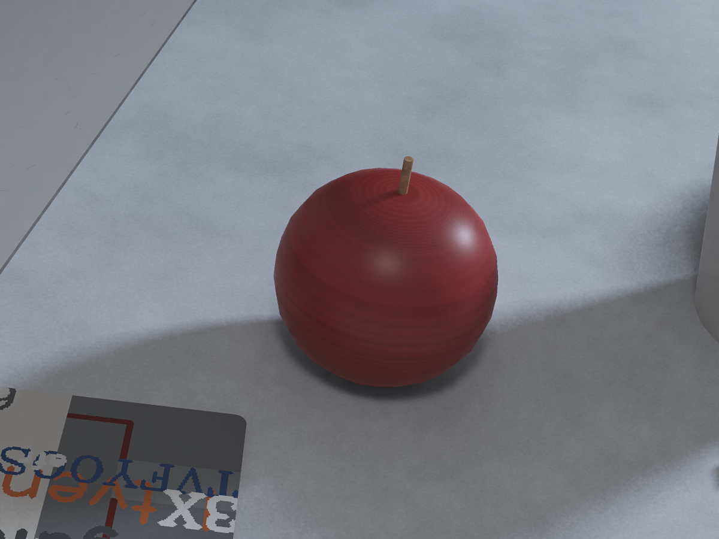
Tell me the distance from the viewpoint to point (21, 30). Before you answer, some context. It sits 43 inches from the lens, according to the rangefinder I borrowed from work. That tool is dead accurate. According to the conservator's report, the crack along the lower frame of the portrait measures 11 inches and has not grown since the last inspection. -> 43 inches
